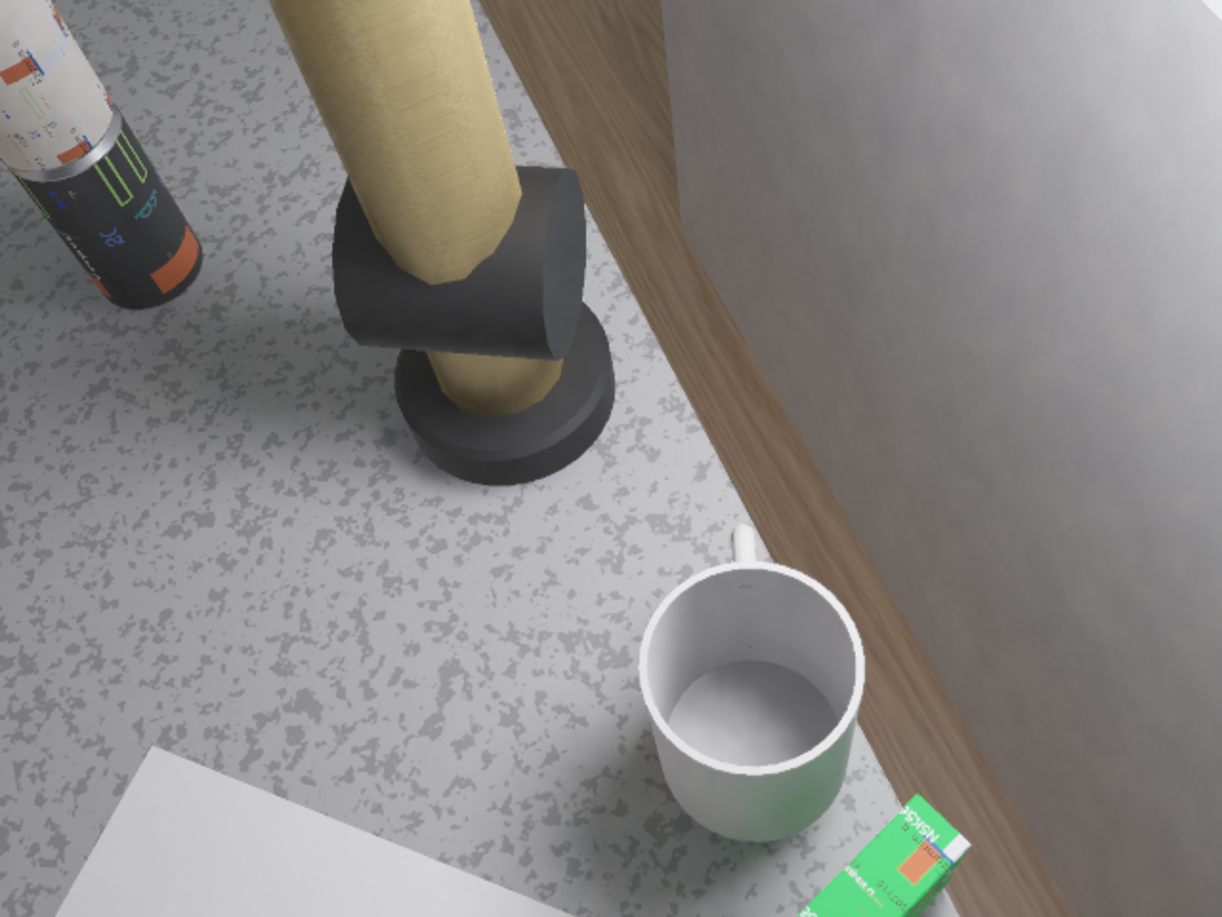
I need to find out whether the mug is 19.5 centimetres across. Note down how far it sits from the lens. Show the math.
True span: about 11.0 cm
Endpoints: (660, 606), (840, 782)
Apparent span = sqrt((840 - 660)^2 + (782 - 606)^2) = 252 px
Focal length: about 1240 px
Depth = focal length * true span / apparent span = 1240 * 11.0 / 252 = 54.1 cm
